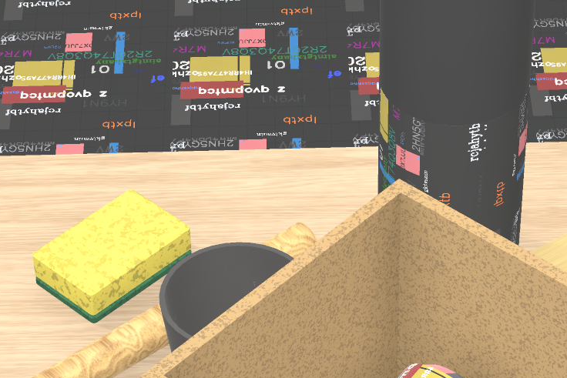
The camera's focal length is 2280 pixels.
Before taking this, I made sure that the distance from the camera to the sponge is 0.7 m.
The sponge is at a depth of 0.7 m.
